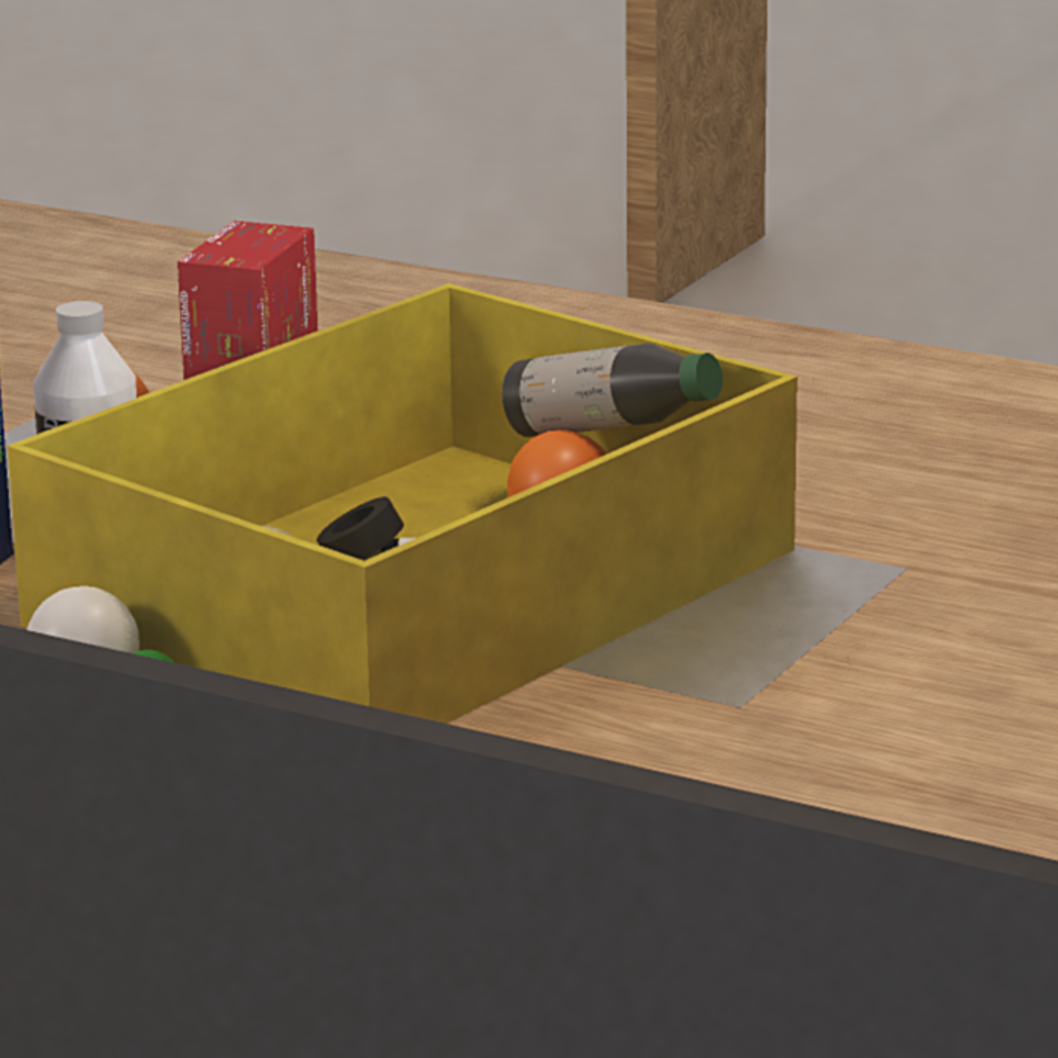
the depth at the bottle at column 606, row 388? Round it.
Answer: roughly 224 cm
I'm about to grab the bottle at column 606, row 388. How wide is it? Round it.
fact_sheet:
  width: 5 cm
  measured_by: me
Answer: 5 cm
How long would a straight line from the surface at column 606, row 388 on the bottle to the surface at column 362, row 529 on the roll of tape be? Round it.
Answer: roughly 18 cm
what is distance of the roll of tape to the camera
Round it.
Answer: roughly 215 cm
